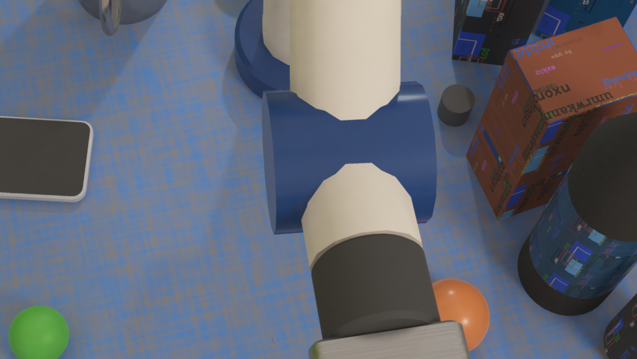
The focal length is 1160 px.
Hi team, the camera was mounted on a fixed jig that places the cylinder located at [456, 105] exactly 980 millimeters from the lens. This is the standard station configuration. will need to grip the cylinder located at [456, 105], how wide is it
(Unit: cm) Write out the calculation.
Depth ≈ 98.0 cm (given)
Opposite edges: (440, 99), (471, 111)
Size in pixels = sqrt((471 - 440)^2 + (111 - 99)^2) = 33 px
Physical size = depth * size in pixels / focal length = 98.0 * 33 / 1160 = 2.8 cm
